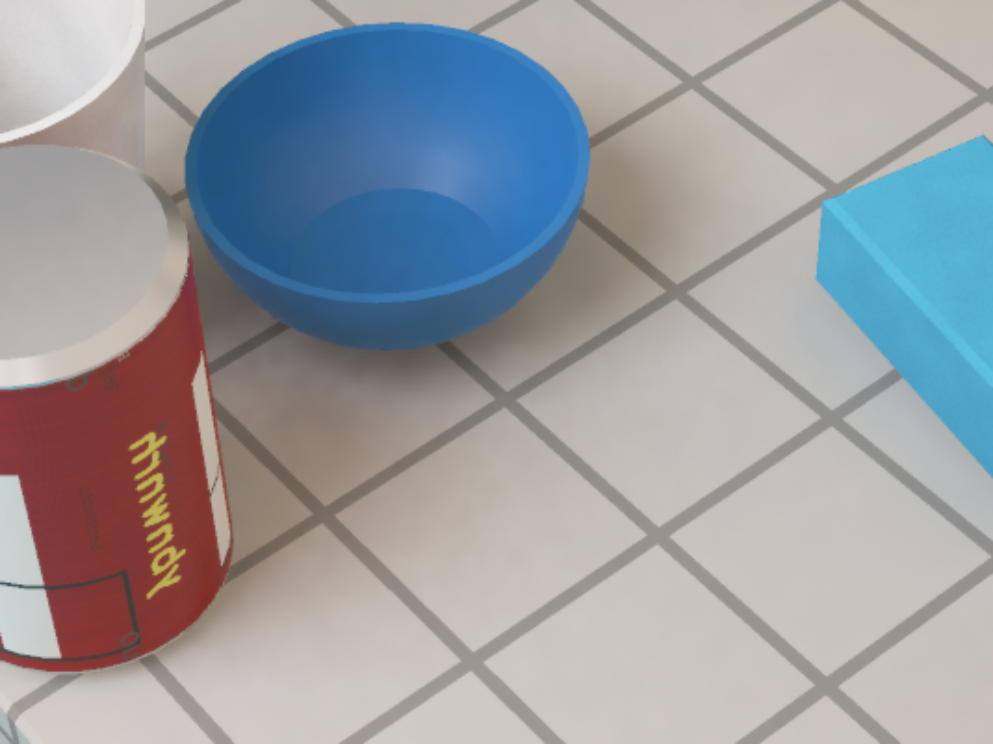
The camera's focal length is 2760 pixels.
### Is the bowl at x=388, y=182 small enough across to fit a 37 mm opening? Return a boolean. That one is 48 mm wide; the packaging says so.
false

